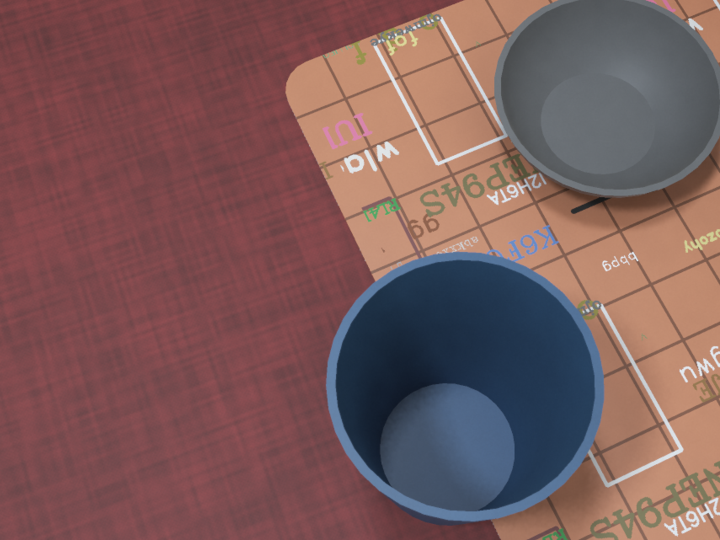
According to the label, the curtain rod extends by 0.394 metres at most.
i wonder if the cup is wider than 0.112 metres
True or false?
False

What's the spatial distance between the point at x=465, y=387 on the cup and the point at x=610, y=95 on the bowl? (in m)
0.16 metres

